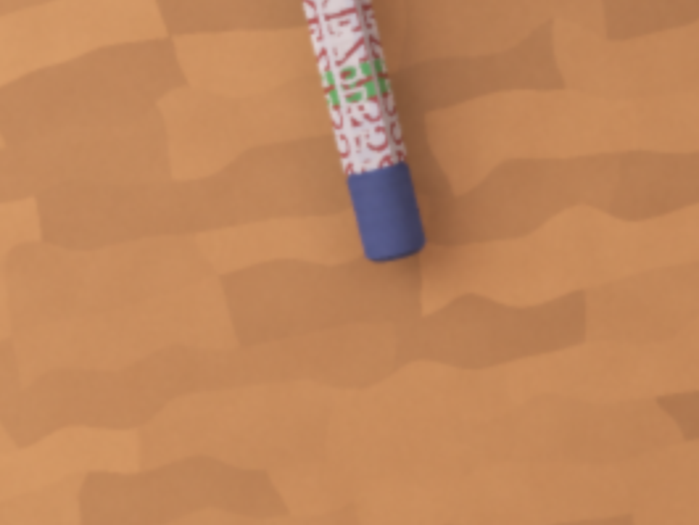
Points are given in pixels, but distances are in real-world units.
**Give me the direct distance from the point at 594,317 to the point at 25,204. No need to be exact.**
4 inches

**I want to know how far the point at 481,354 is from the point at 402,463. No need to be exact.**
1 inch

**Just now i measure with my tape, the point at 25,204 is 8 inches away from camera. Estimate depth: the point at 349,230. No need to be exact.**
8 inches

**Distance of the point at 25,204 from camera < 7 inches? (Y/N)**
N

